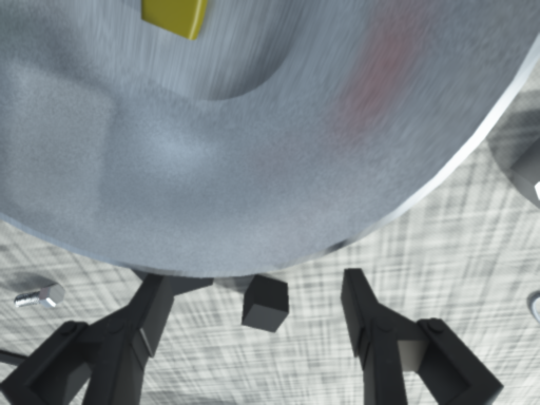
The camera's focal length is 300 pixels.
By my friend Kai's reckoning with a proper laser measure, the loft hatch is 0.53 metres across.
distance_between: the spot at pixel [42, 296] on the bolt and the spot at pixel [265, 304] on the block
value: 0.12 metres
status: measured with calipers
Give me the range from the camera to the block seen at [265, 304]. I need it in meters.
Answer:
0.151 metres
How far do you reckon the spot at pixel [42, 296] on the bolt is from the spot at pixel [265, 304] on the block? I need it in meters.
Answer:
0.12 metres
